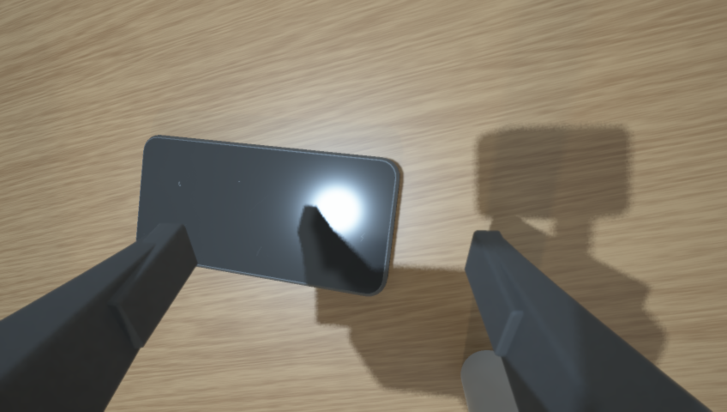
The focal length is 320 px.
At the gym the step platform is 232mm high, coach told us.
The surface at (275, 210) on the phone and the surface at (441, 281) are 90mm apart.
